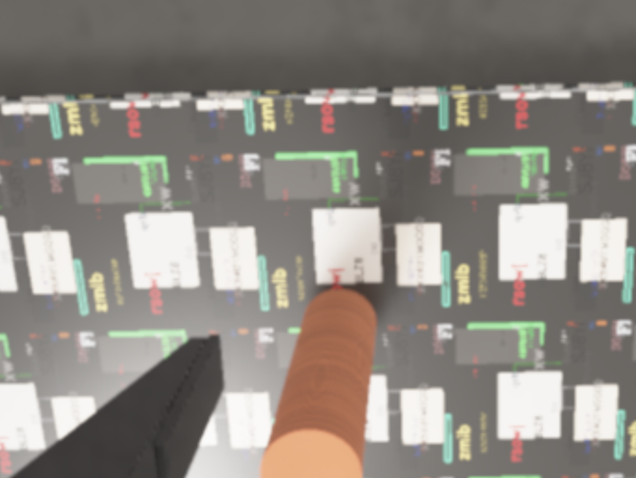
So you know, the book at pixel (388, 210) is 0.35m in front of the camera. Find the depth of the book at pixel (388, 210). 0.35m.
